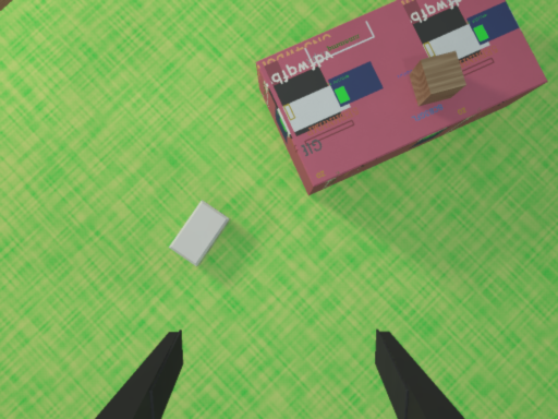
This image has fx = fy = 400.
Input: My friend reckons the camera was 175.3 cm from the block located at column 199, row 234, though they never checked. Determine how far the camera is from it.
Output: ~25.5 cm.
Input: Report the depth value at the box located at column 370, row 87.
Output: ~22.9 cm.
